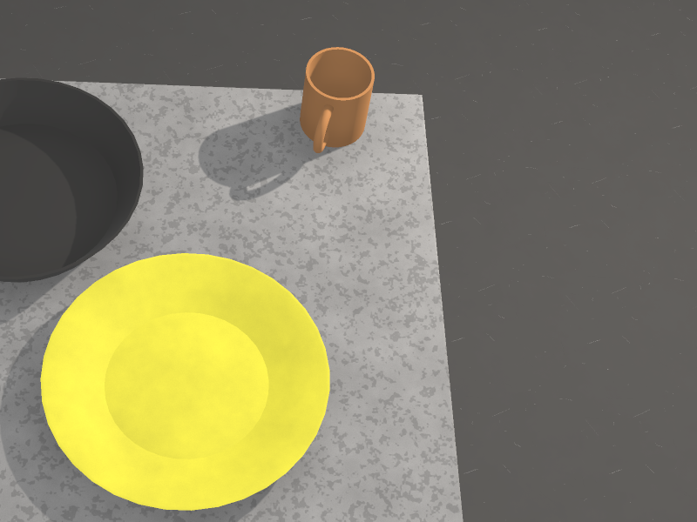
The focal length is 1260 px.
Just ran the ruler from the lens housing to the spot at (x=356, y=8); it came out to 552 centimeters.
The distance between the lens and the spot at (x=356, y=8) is 552 centimeters.
